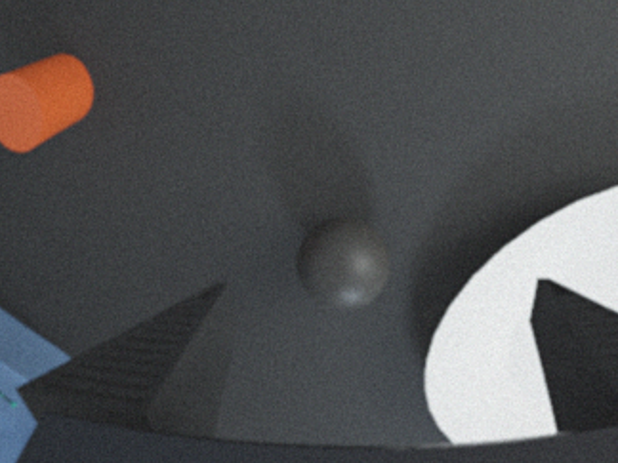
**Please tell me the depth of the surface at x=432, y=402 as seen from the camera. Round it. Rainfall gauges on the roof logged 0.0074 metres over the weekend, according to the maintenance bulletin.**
That's 0.25 metres.

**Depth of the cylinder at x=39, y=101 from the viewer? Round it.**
It's 0.17 metres away.

